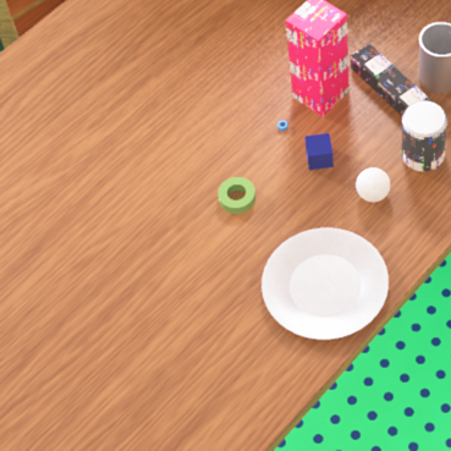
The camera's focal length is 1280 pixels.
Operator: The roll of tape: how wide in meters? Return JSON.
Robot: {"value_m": 0.06}
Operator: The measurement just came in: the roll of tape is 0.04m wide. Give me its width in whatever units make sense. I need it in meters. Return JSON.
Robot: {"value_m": 0.04}
